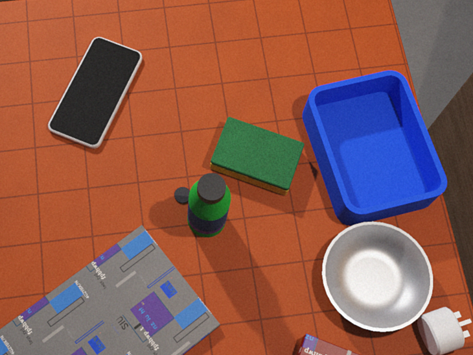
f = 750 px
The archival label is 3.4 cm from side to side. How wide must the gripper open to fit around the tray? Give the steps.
Depth ≈ 88.8 cm
Edge pixels: (319, 165), (426, 128)
Apparent span = √((426 - 319)² + (165 - 128)²) = 113 px
Real span = depth × apparent span / focal length = 88.8 × 113 / 750 = 13.4 cm
